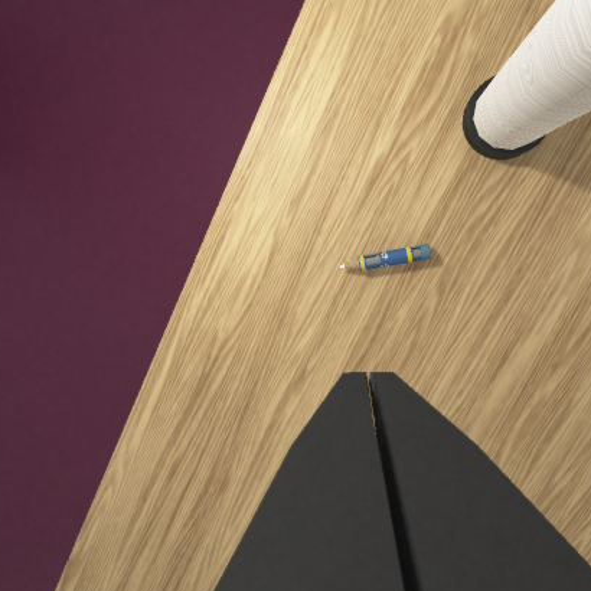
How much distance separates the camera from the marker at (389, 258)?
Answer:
37.1 cm
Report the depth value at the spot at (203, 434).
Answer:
51.2 cm
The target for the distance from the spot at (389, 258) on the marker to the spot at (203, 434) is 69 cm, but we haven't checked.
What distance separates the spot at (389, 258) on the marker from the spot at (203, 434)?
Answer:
36 cm
